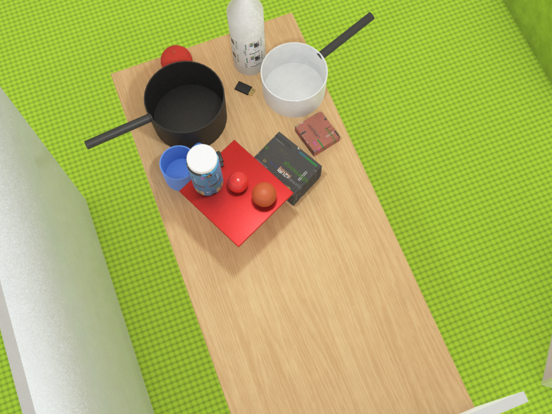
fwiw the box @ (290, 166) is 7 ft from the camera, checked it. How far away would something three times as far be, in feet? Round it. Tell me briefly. It works out to 21 ft.
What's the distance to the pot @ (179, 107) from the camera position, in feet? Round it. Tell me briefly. The camera is 8 ft from the pot @ (179, 107).
